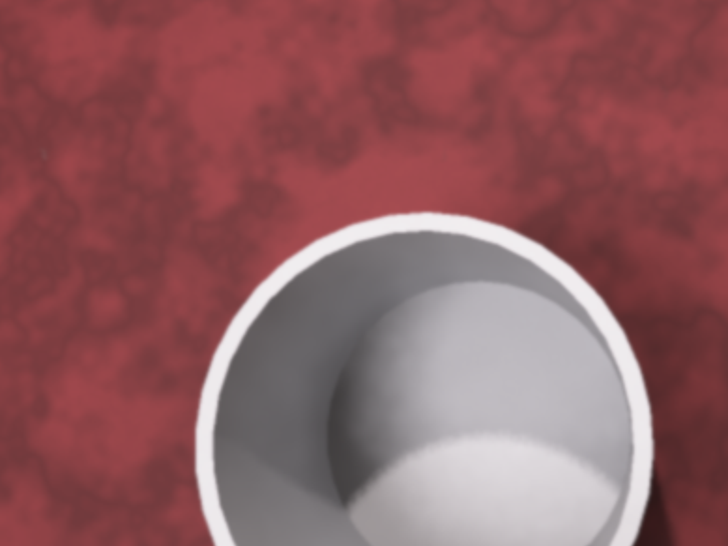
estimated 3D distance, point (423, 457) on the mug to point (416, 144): 3.1 inches
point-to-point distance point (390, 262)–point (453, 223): 1.3 inches
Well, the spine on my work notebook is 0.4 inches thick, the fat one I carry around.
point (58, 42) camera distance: 12.1 inches
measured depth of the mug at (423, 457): 10.4 inches
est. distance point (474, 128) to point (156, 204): 3.4 inches
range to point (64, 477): 11.4 inches
